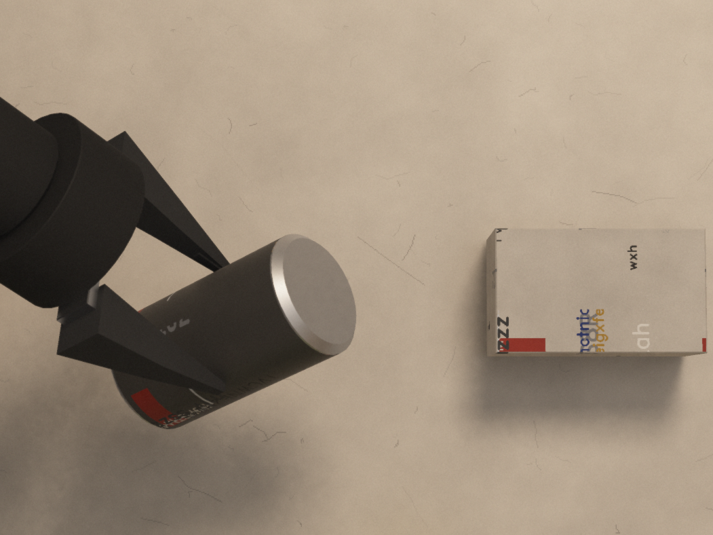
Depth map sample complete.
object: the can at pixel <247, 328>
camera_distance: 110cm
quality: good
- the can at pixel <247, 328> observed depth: 110cm
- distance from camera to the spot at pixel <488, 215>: 134.9cm
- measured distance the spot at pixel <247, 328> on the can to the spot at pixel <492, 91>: 36cm
